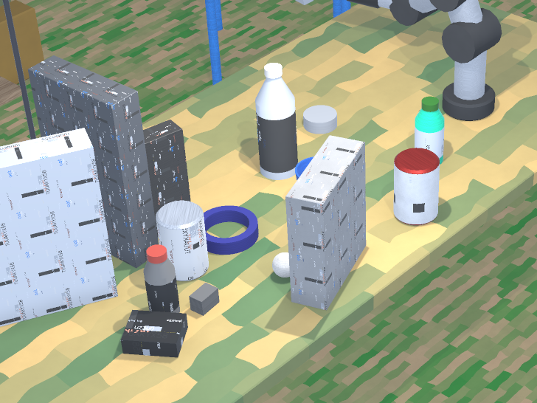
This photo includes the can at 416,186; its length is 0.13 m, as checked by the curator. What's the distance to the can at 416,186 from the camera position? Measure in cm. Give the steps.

Physical size = 13.0 cm (your figure)
Opposite edges: (416, 147), (416, 224)
Size in pixels = 224 − 147 = 77 px
Focal length ≈ 1270 px
Distance = focal length × physical size / size in pixels = 1270 × 13.0 / 77 = 214.4 cm
